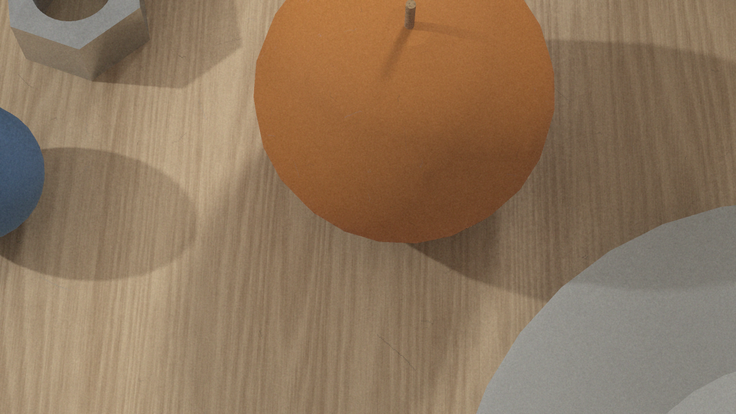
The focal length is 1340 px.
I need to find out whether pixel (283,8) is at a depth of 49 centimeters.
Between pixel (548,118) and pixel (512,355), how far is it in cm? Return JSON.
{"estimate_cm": 6}
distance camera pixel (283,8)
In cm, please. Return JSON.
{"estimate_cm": 35}
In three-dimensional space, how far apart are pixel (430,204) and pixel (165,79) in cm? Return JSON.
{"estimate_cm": 11}
